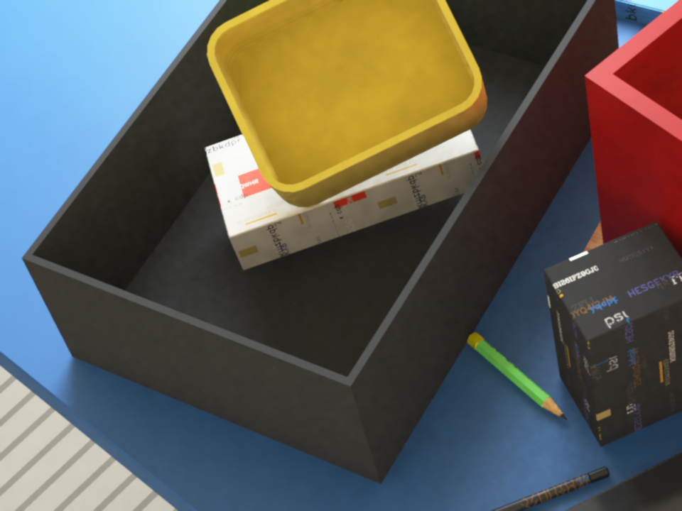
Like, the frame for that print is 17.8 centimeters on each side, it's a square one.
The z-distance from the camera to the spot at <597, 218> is 136.8 centimeters.
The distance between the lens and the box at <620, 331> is 116.2 centimeters.
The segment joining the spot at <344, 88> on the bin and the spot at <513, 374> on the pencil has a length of 23.1 centimeters.
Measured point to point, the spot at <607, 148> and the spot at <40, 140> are 51.7 centimeters apart.
